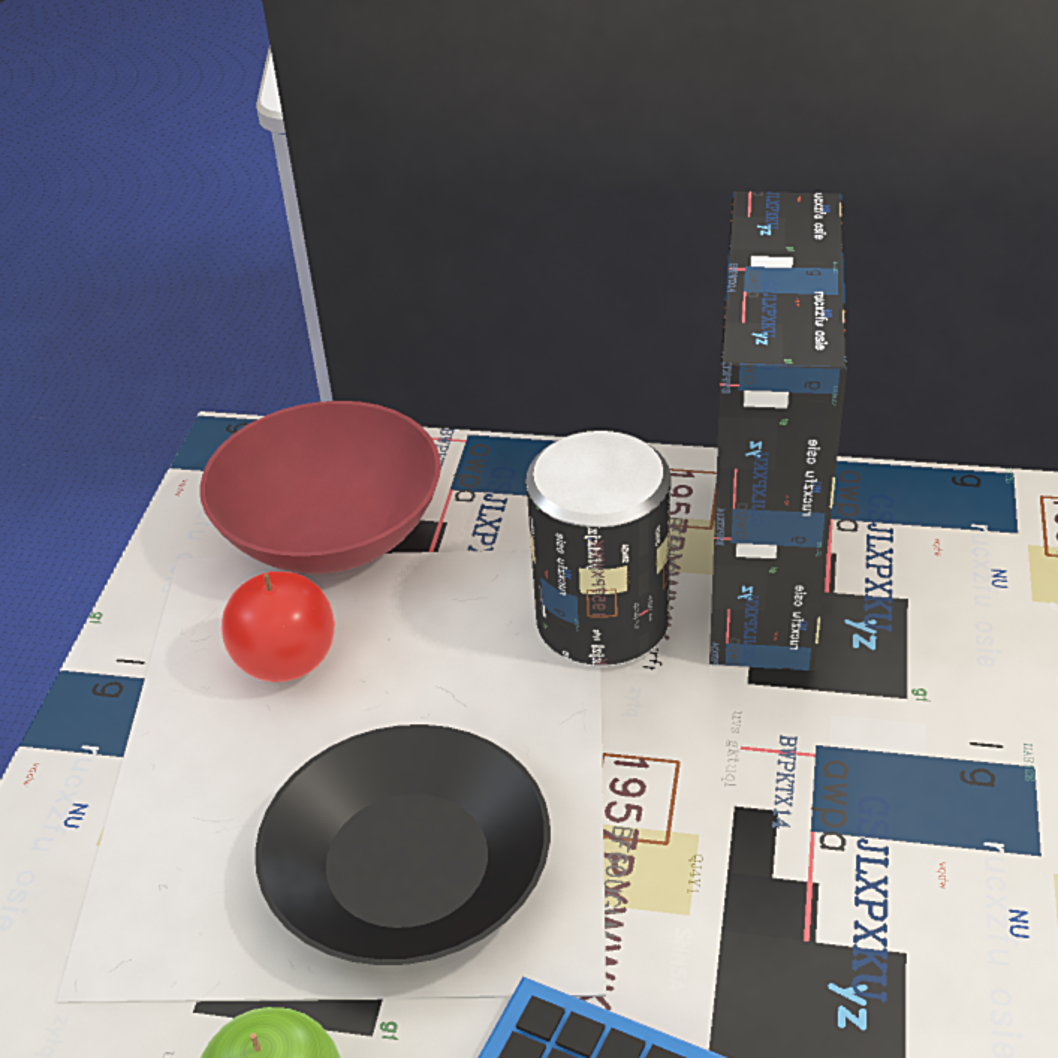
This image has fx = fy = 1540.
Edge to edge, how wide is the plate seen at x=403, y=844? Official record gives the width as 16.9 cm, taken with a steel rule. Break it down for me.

Physical span = 16.9 cm (as stated)
Answer: 16.9 cm
